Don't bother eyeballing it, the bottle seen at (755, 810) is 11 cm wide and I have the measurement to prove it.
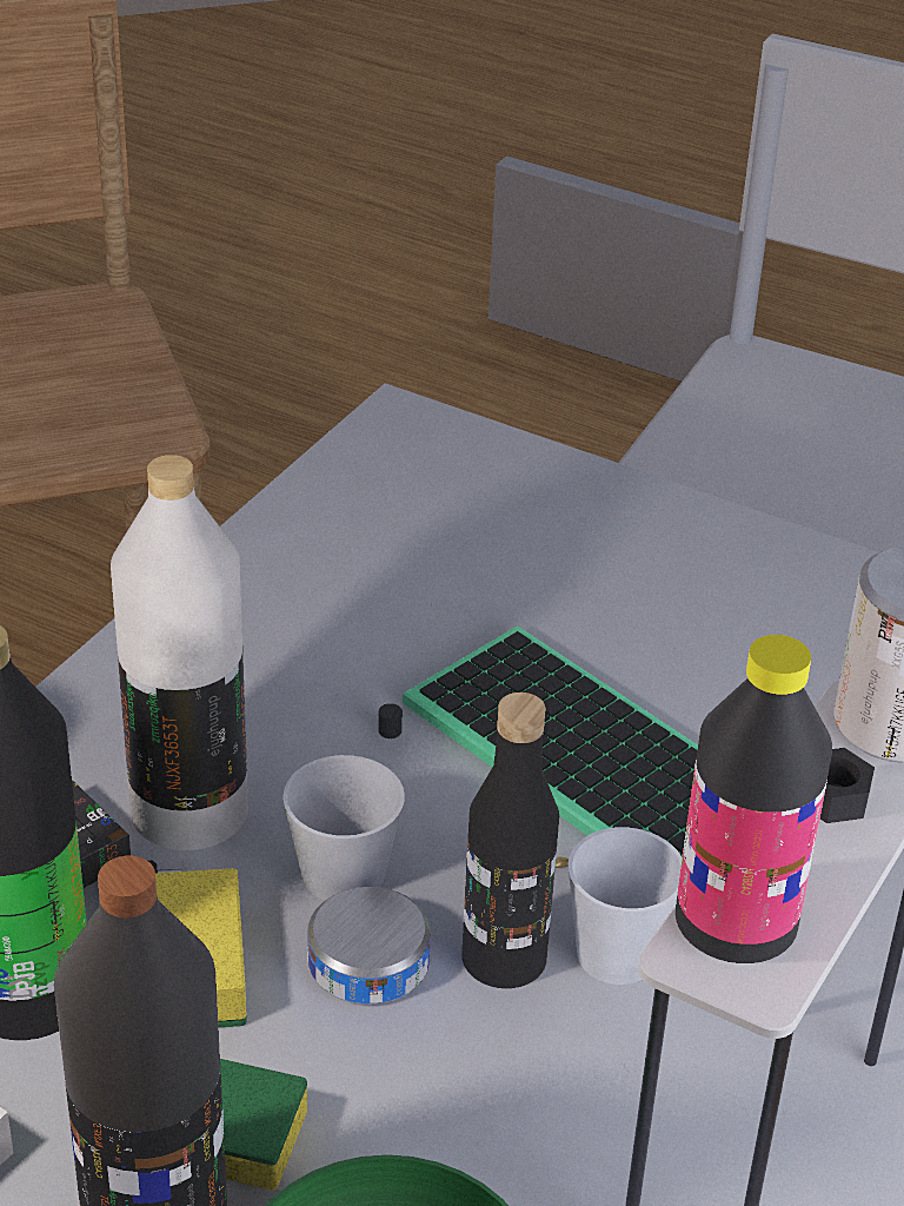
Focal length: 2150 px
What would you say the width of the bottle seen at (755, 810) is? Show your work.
Physical span ≈ 11.0 cm (as stated)
Answer: 11.0 cm
